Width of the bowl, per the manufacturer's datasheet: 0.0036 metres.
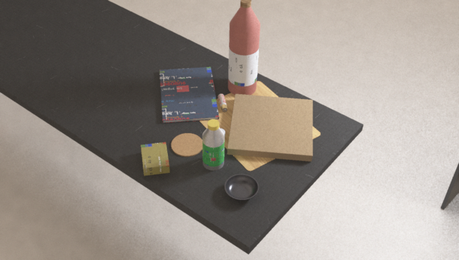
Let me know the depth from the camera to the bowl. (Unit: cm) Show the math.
0.0036 metres can't be right, so I'll go by the picture.
Actual size ≈ 8.8 cm
Opposite edges: (224, 187), (258, 187)
Size in pixels = 258 - 224 = 34 px
Focal length ≈ 610 px
Depth = focal length · actual size / size in pixels = 610 · 8.8 / 34 = 157.9 cm
